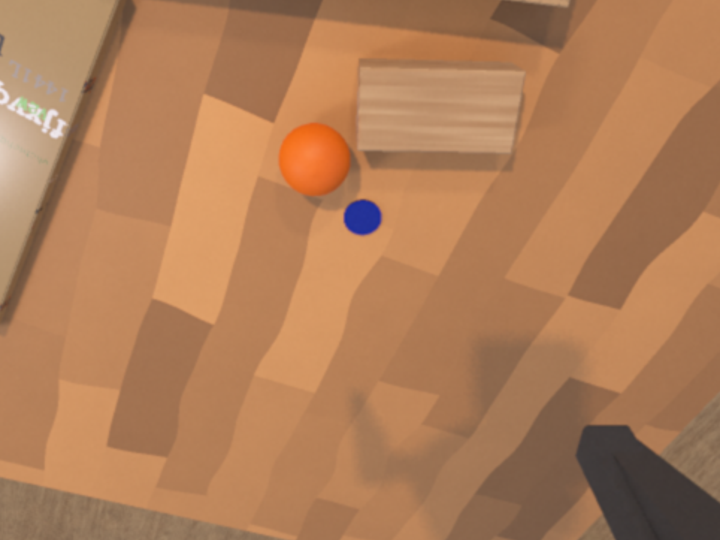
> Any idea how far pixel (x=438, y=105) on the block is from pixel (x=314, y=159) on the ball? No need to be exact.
Approximately 3 in.
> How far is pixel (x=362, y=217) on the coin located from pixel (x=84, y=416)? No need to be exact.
roughly 11 in
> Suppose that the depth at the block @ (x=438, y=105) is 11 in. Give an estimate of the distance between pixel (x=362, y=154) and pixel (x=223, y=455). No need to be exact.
I get 11 in.
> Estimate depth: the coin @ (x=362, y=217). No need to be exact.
Depth: 13 in.
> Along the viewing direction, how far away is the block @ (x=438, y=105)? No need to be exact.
The depth is 11 in.
